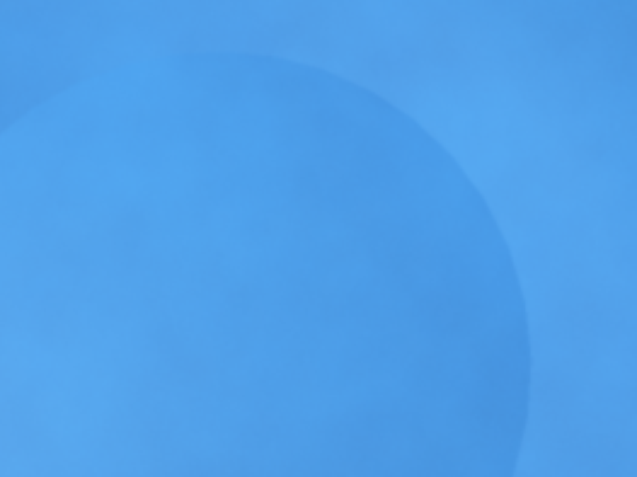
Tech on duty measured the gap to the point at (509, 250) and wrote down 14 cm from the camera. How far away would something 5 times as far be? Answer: 70 cm.
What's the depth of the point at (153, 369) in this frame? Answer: Approx. 13.5 cm.
